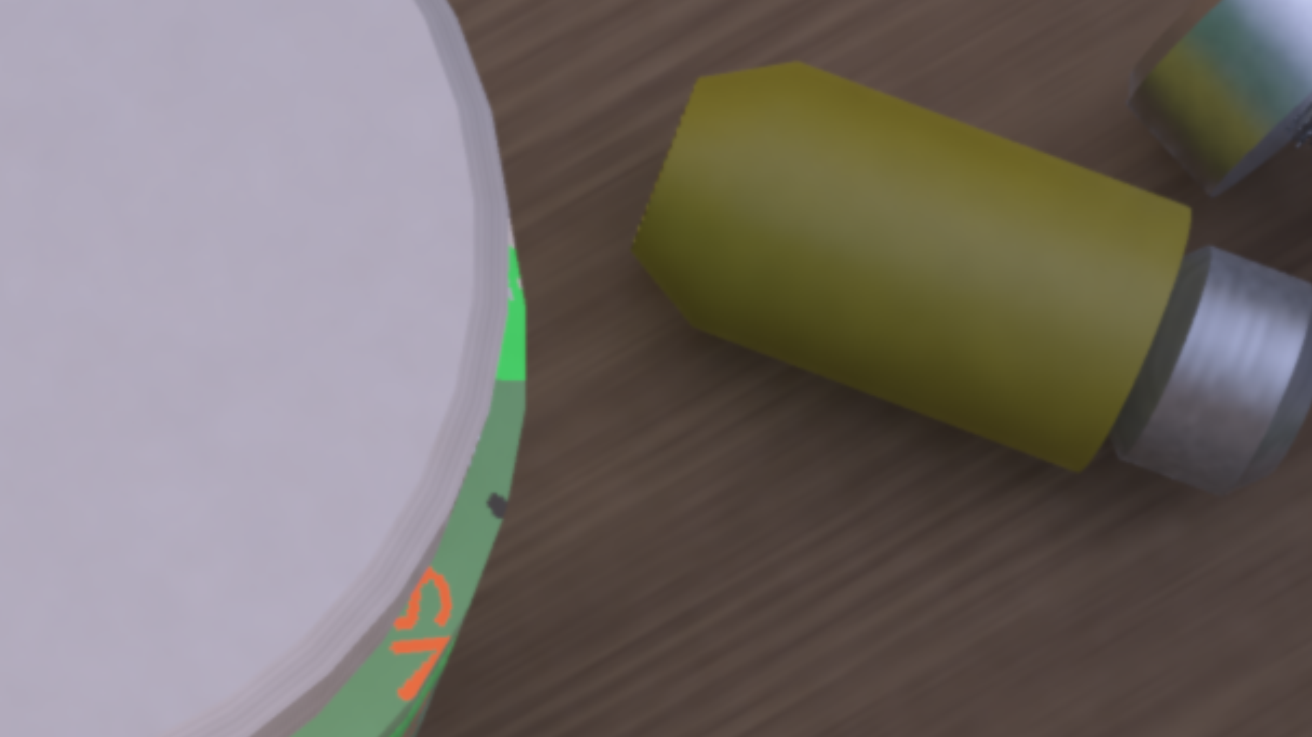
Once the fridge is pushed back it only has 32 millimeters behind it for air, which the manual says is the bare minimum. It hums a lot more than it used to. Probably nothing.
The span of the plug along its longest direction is 54 millimeters.
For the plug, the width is 22 millimeters.
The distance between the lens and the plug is 310 millimeters.
